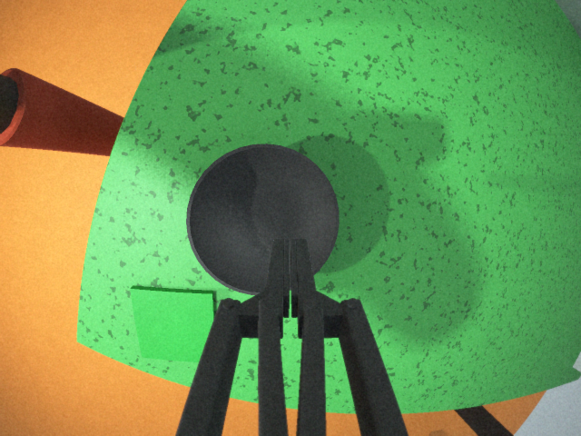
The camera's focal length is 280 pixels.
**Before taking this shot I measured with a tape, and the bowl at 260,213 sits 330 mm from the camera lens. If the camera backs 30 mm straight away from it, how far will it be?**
360 mm

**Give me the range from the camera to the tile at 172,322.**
approx. 325 mm

